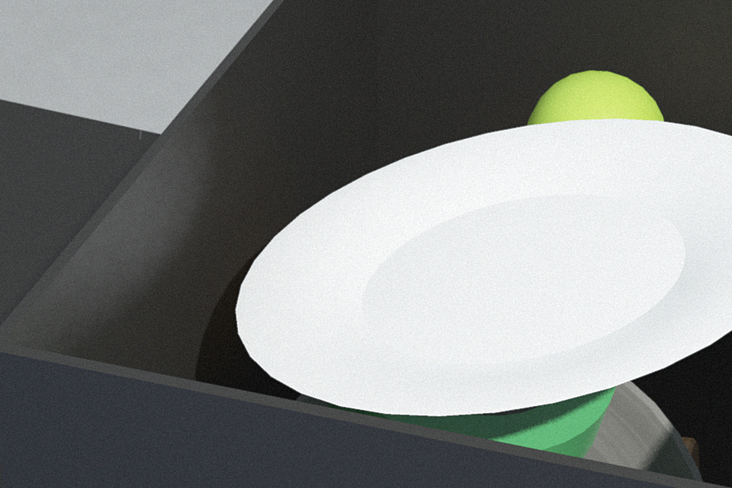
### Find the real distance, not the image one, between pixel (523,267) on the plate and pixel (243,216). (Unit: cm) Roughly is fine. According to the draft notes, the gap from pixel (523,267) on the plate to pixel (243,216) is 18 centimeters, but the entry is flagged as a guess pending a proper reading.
13 centimeters

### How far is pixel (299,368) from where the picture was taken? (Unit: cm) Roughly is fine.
60 centimeters

